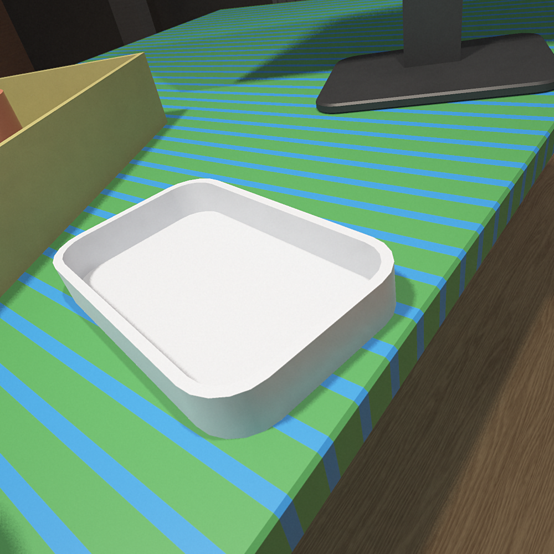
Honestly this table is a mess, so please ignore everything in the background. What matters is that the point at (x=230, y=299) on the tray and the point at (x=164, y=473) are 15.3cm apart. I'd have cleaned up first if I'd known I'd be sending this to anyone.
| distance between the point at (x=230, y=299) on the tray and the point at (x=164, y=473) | 15.3cm |
